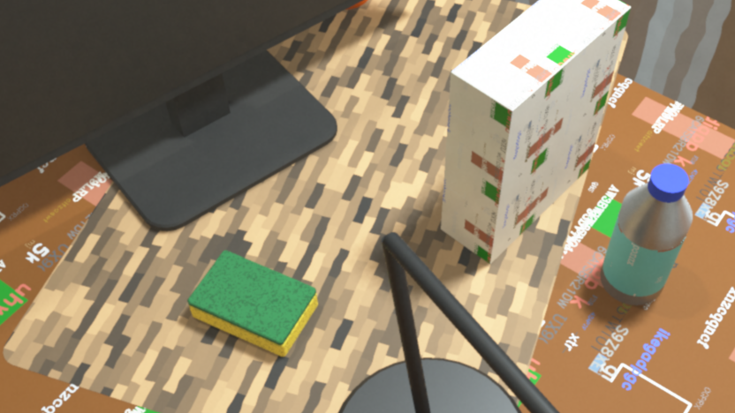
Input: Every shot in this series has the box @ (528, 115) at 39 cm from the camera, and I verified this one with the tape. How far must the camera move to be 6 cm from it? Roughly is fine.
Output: 33 cm
